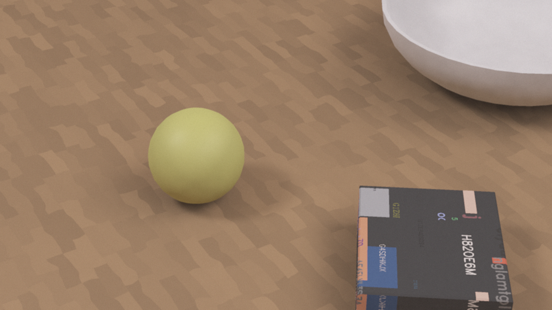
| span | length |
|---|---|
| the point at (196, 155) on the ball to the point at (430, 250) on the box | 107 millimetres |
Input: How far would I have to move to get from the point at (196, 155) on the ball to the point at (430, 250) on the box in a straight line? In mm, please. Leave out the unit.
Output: 107
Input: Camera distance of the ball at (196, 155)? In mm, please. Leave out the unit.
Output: 441
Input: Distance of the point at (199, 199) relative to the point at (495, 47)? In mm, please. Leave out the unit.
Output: 222
